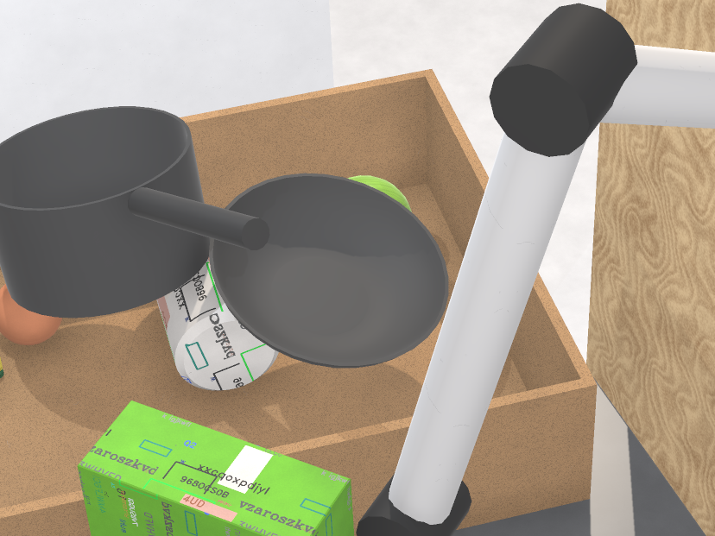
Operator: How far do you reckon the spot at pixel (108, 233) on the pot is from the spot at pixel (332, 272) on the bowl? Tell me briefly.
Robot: About 202 millimetres apart.
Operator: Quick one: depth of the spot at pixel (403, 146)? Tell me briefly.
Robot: 1689 millimetres from the camera.
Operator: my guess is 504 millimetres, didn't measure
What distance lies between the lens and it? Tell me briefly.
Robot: About 1689 millimetres.
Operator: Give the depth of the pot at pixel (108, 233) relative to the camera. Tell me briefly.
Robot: 1423 millimetres.
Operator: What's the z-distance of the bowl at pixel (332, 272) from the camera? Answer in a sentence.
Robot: It's roughly 1538 millimetres from the lens.
